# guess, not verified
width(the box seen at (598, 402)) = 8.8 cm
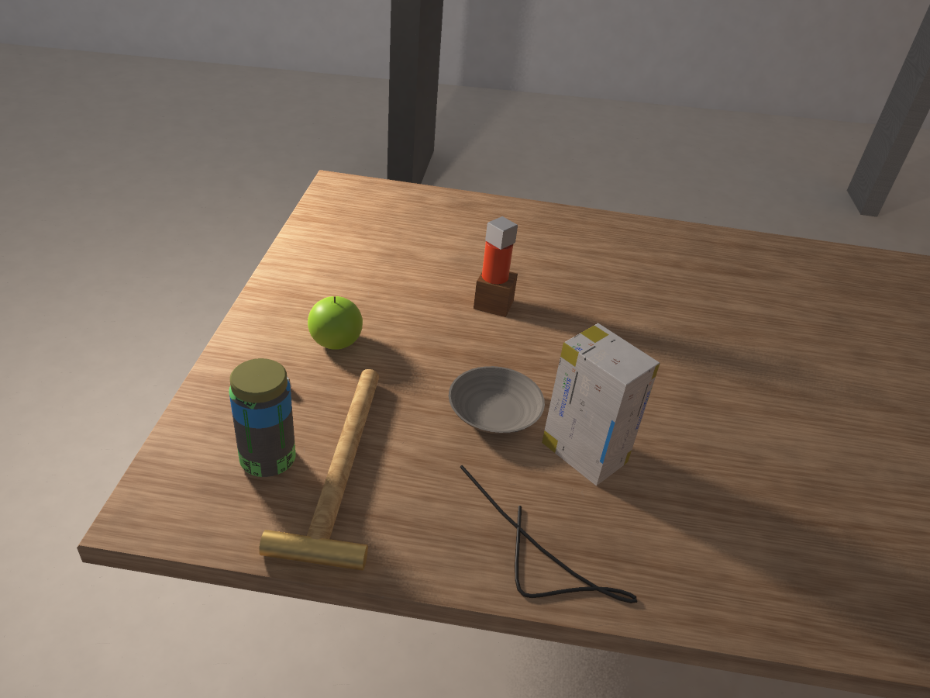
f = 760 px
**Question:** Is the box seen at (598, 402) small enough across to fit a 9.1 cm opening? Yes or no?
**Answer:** no

